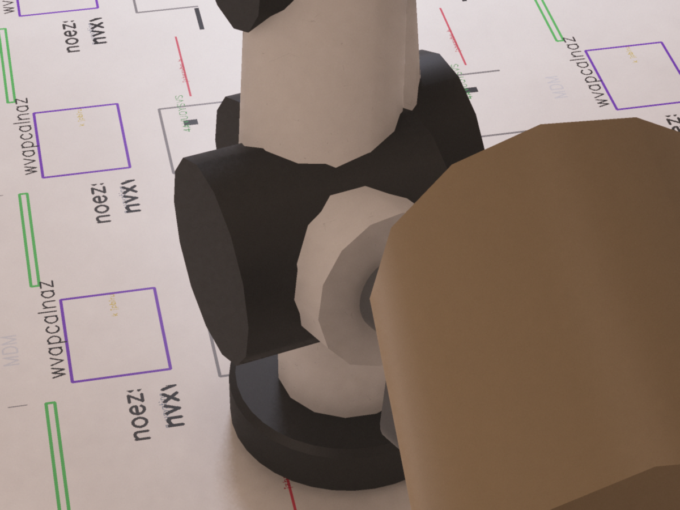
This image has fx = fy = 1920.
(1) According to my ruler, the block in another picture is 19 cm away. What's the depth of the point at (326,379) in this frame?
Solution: 111.7 cm
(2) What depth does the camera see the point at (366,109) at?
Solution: 96 cm
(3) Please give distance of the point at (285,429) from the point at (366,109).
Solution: 24.5 cm
